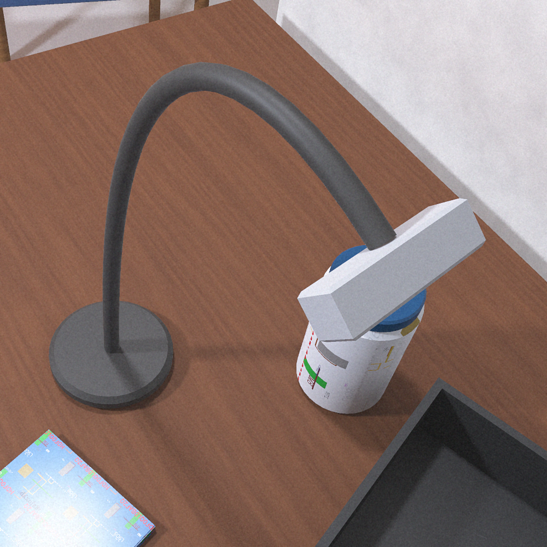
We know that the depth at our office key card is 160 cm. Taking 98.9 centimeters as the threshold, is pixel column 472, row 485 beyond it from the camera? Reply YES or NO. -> NO.
